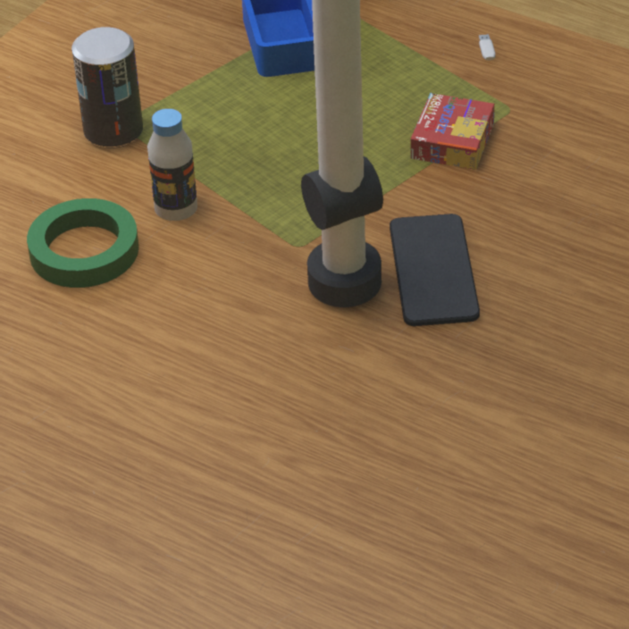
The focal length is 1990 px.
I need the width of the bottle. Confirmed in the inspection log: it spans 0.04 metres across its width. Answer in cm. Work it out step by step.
Physical size = 4.0 cm, as given
No estimate is needed, so the answer is 4.0 cm.
